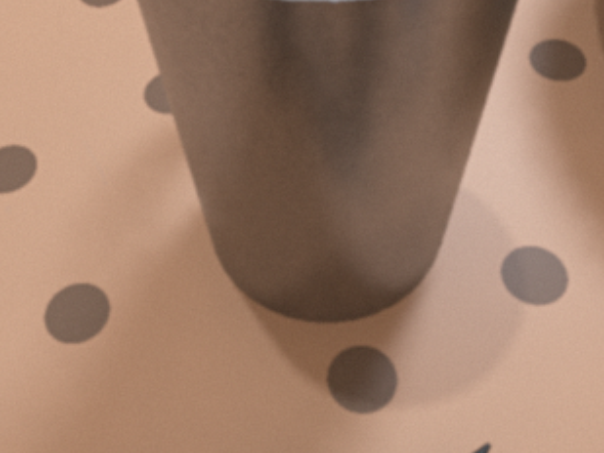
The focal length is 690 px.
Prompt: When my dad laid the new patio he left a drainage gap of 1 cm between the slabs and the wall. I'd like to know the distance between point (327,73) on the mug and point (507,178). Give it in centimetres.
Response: 12

